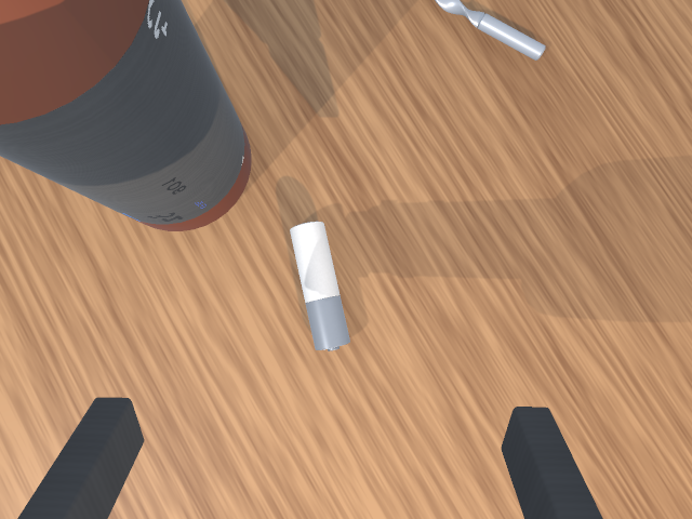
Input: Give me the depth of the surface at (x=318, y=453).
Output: 7 inches
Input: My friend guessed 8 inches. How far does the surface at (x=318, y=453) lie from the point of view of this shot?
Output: 7 inches
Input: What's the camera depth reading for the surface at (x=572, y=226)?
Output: 7 inches
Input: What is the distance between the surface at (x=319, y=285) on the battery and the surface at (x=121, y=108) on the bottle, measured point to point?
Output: 4 inches
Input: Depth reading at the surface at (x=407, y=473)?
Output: 7 inches
